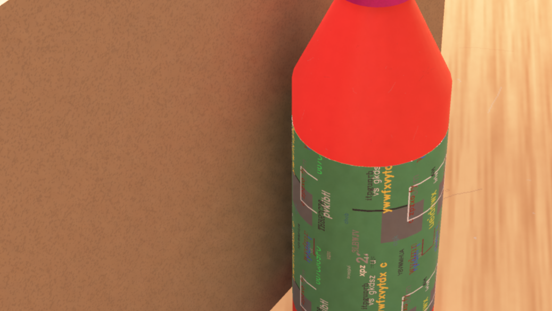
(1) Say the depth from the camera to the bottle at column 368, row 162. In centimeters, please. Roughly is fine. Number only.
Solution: 52
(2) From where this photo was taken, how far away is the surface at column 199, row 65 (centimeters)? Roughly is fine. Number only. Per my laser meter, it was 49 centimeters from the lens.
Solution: 49
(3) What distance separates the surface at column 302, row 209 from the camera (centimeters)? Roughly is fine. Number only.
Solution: 55
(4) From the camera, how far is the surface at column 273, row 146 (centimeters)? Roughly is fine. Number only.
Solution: 56
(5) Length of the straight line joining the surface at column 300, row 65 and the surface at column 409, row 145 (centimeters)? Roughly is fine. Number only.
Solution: 5
